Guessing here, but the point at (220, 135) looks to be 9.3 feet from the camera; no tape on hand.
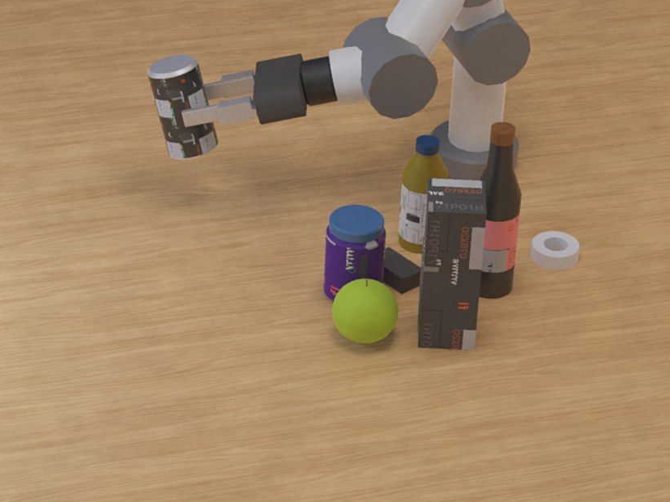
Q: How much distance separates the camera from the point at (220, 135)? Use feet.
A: ~11 feet
